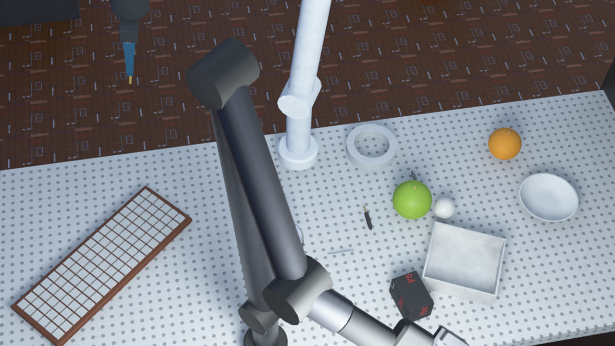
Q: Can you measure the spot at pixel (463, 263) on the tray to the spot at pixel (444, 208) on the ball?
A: 11.8 cm.
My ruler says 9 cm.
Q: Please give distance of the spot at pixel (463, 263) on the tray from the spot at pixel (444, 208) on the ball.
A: 9 cm.
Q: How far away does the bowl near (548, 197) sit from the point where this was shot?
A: 137.2 cm.
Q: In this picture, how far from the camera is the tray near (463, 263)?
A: 129.7 cm.
